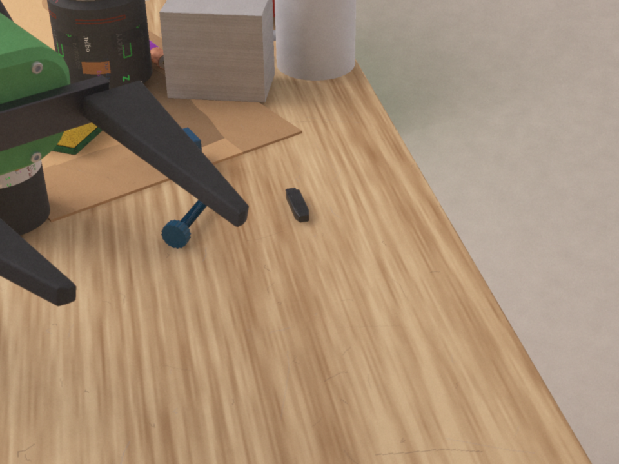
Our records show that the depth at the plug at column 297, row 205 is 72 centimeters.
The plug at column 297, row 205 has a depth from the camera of 72 centimeters.
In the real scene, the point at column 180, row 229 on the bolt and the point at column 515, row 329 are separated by 131.1 centimeters, point to point.
